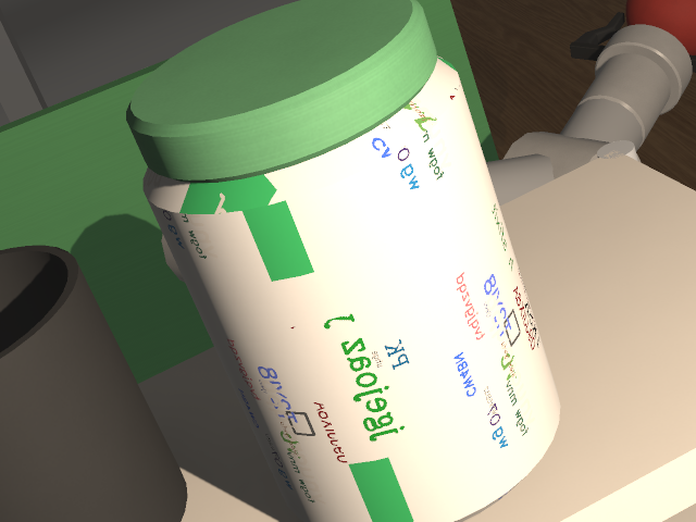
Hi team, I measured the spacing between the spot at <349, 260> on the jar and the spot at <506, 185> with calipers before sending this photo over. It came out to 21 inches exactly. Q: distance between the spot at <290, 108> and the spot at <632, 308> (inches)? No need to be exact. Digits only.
6
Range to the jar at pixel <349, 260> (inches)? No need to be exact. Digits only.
10
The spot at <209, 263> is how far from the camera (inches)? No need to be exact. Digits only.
10
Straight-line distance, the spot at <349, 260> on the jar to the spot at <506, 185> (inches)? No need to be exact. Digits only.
21
